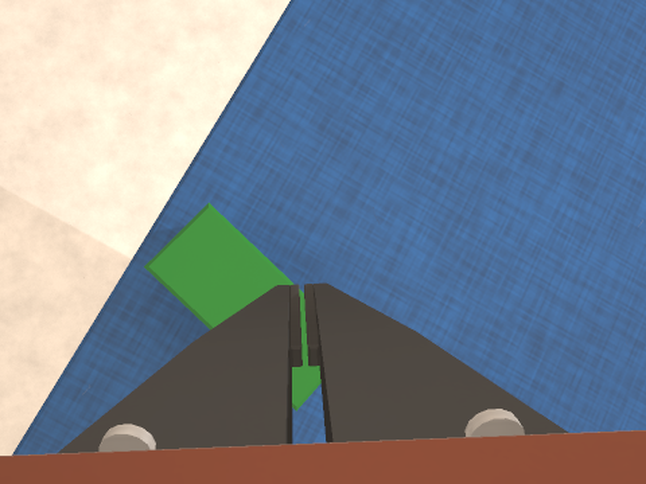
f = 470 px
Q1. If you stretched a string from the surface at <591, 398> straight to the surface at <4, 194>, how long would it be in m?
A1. around 1.05 m

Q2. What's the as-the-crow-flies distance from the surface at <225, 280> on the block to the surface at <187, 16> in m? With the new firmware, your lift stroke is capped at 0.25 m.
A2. around 1.05 m

